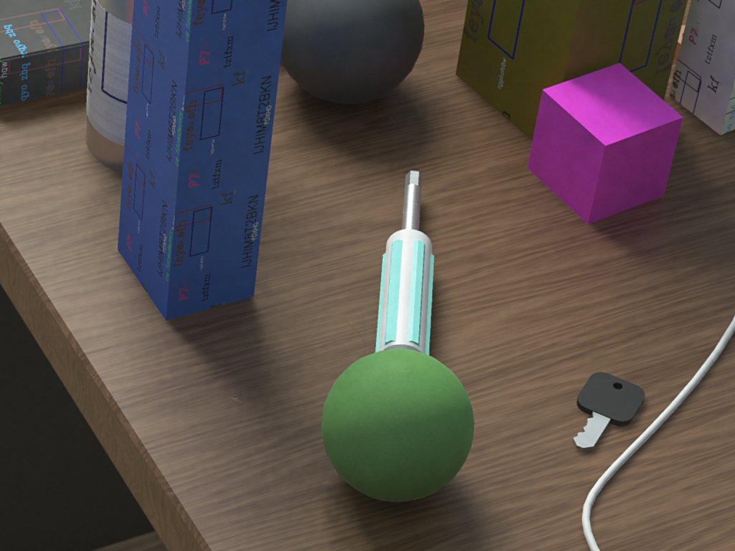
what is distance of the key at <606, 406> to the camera roughly 1.005 meters
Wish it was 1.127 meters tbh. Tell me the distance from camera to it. roughly 1.005 meters
